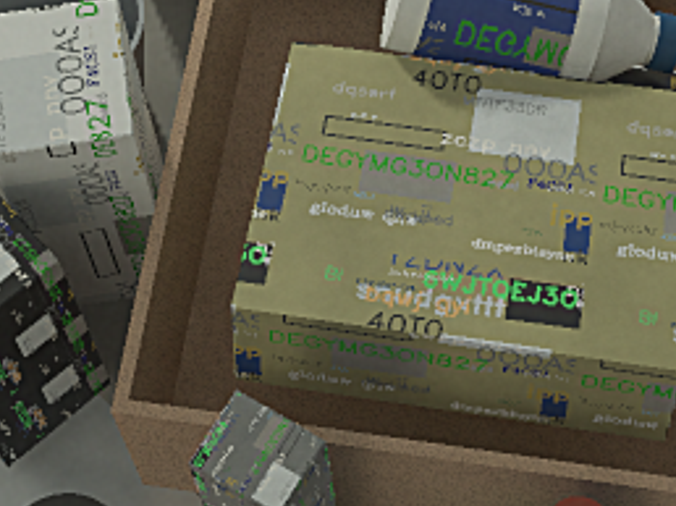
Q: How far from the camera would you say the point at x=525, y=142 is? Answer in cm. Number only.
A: 101.5
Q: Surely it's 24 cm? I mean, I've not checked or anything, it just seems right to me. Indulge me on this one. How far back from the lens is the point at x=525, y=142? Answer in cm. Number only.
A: 101.5
